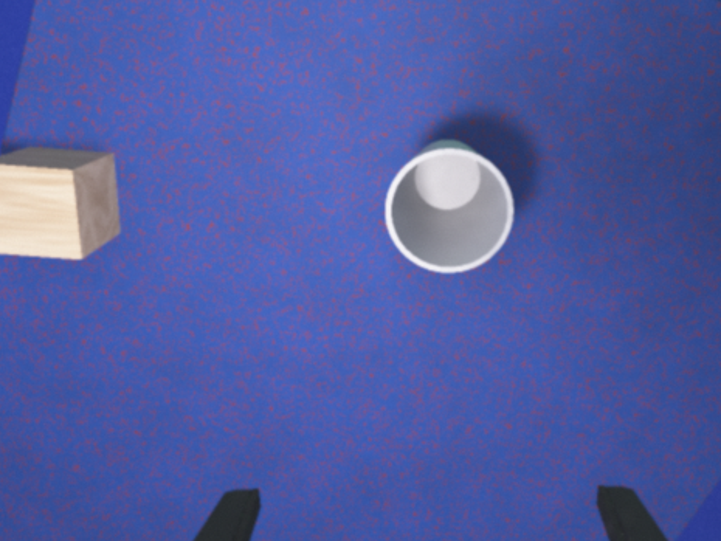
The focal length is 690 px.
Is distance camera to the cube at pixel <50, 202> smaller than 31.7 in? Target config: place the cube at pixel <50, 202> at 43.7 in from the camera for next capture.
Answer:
Yep.
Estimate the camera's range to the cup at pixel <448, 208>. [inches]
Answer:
20.4 in.
